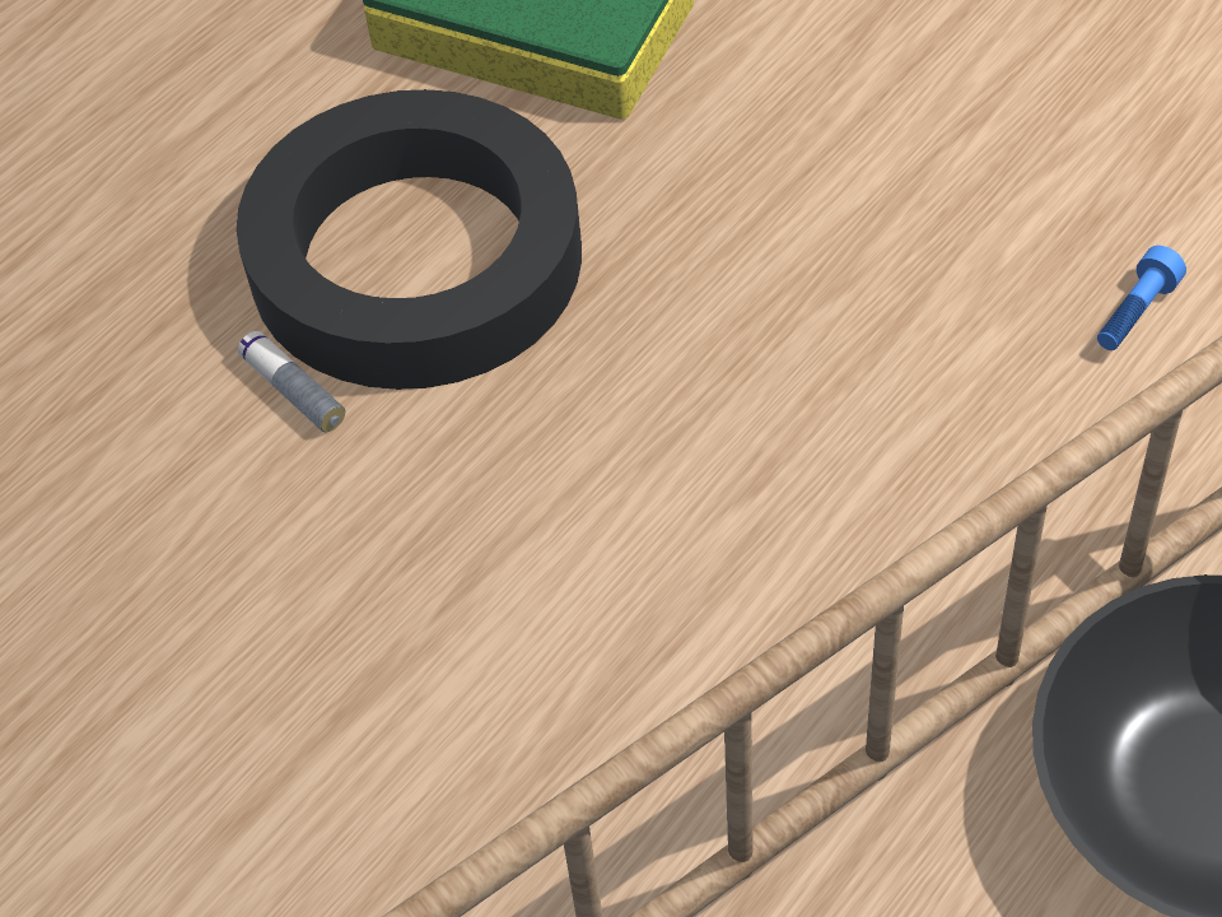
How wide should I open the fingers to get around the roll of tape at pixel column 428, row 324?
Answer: 4.4in
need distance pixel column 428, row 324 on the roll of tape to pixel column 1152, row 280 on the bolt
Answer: 9.4in
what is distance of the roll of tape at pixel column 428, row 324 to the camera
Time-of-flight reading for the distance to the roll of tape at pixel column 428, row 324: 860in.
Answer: I think there's been a mix-up: it looks like 27.8in, not 860in.
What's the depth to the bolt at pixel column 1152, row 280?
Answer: 28.8in
